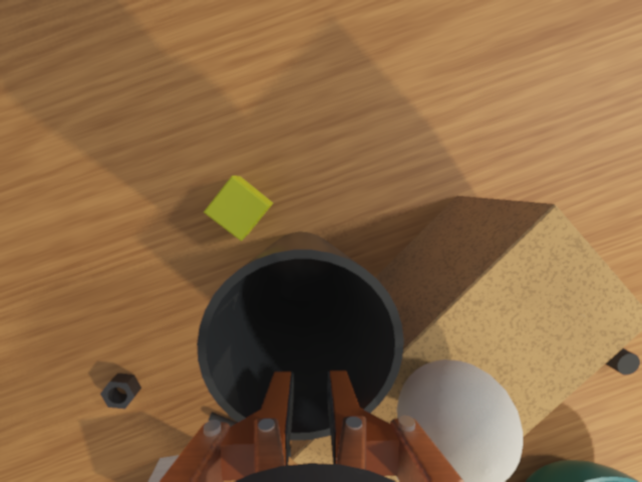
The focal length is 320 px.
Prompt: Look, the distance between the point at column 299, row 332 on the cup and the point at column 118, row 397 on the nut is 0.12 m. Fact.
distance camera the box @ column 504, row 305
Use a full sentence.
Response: The distance between the lens and the box @ column 504, row 305 is 0.114 m.

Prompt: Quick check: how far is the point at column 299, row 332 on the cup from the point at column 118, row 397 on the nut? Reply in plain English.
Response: Straight-line distance, the point at column 299, row 332 on the cup to the point at column 118, row 397 on the nut: 0.12 m.

